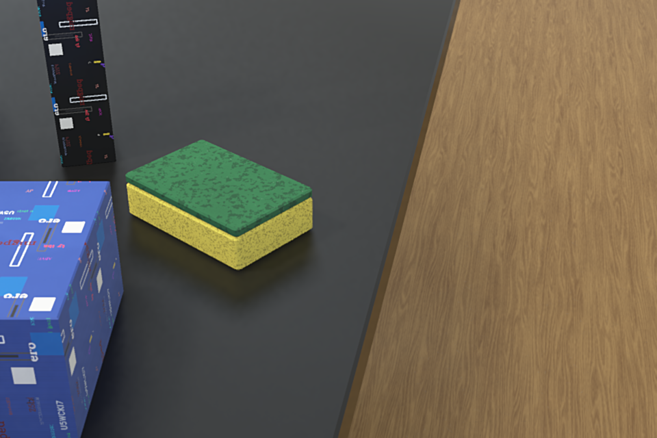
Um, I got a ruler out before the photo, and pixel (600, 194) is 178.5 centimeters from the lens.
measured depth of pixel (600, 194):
178.5 centimeters
